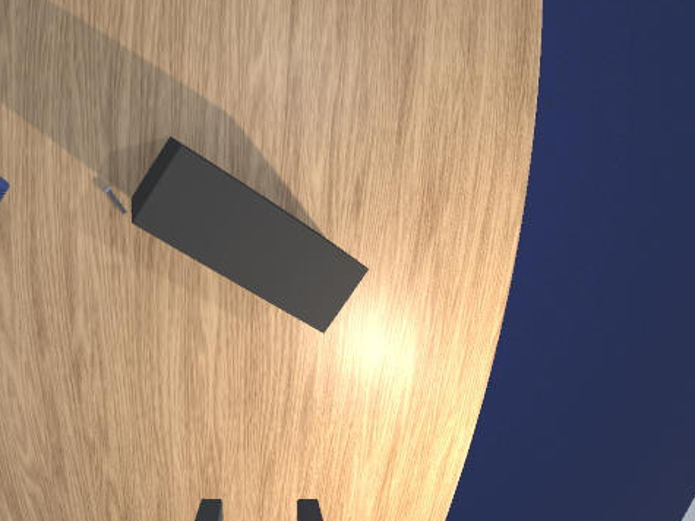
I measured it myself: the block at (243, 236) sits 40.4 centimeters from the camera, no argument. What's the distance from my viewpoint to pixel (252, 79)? ~47.1 centimeters.
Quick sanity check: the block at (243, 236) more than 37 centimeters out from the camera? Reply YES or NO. YES.
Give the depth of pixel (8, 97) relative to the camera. ~38.1 centimeters.
